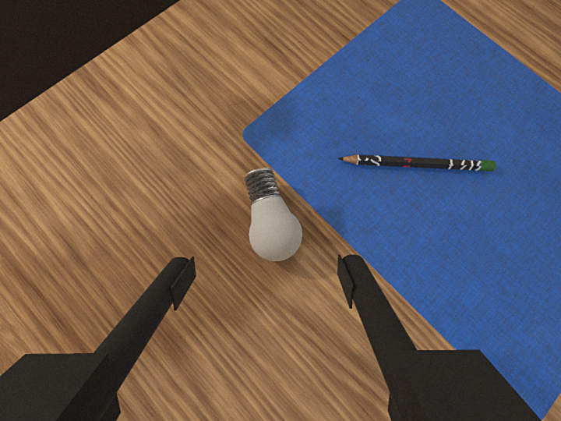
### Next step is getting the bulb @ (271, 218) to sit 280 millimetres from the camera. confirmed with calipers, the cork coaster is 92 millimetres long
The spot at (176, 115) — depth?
282 millimetres

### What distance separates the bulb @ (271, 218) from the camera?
219 millimetres

